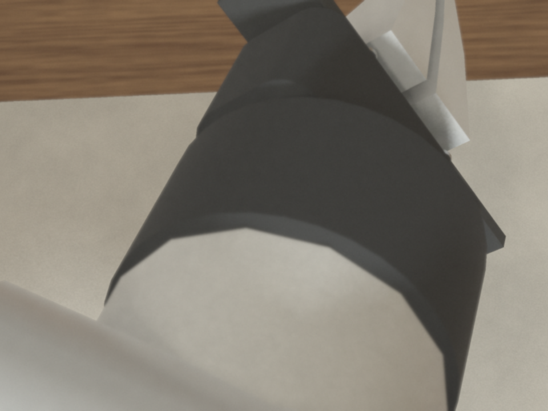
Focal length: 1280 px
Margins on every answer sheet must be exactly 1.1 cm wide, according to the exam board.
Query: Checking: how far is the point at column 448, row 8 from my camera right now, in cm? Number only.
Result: 37.4
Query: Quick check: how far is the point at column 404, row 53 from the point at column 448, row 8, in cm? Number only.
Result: 6.1
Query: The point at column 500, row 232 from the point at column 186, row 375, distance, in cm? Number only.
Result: 15.9
